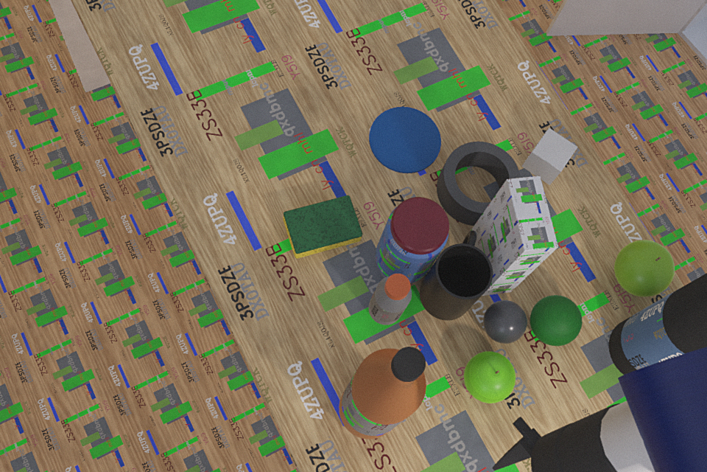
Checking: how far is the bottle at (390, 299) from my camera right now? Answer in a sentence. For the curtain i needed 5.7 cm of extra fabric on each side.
The camera is 97.5 cm from the bottle at (390, 299).
